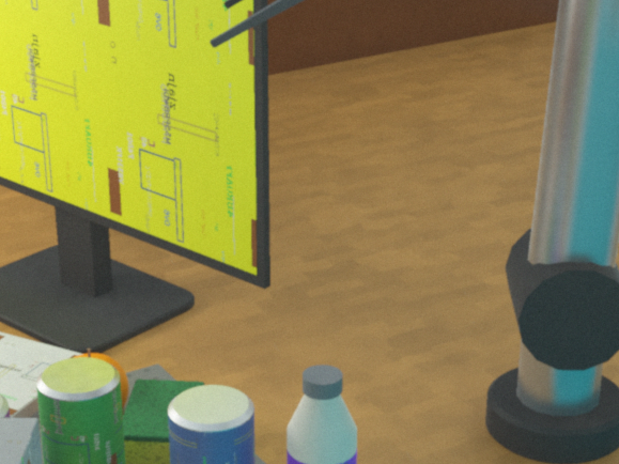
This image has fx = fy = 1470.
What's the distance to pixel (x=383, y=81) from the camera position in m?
2.221
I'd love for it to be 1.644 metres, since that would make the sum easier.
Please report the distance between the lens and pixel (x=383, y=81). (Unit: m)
2.221
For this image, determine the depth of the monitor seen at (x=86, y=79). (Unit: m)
1.416
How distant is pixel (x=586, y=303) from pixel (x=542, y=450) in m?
0.141
